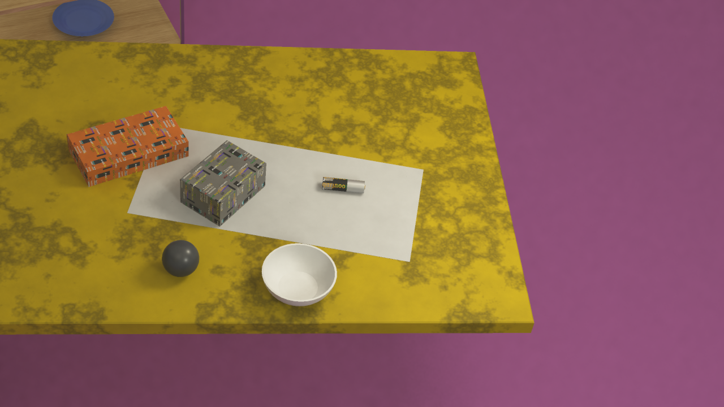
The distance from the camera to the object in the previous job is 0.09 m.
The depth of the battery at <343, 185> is 1.96 m.
